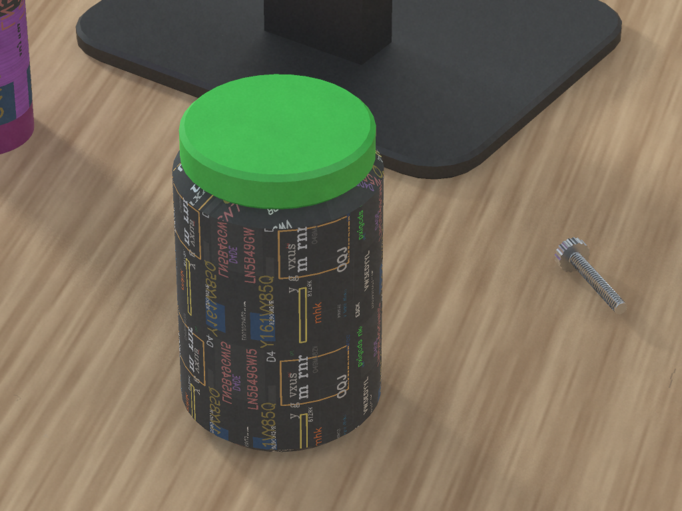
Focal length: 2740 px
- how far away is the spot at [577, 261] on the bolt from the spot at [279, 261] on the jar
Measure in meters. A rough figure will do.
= 0.19
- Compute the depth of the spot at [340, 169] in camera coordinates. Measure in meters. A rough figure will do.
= 0.98
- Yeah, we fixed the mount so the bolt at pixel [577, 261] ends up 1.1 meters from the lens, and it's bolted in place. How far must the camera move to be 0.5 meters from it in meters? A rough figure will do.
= 0.6
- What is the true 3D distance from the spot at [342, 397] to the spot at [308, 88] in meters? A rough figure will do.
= 0.11
